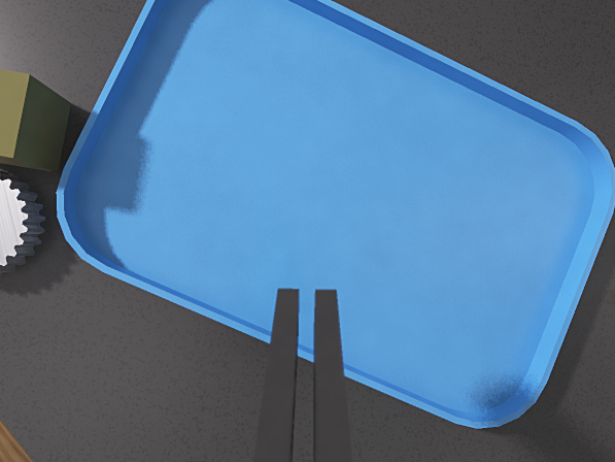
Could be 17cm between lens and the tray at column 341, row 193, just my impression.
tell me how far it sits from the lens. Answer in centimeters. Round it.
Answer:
About 20cm.
